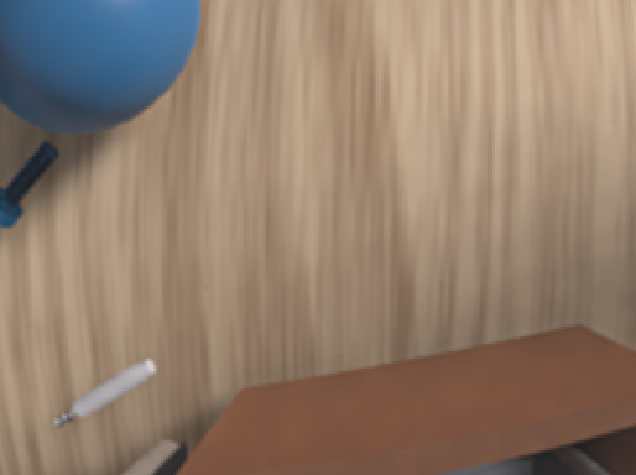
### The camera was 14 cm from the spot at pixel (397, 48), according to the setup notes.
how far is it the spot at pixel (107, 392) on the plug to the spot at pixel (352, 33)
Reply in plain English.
It comes to 13 cm.

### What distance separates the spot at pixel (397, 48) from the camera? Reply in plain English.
It's 14 cm away.

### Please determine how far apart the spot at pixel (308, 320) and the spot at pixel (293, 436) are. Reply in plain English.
4.7 cm

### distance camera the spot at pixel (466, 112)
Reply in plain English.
13.8 cm from the camera.

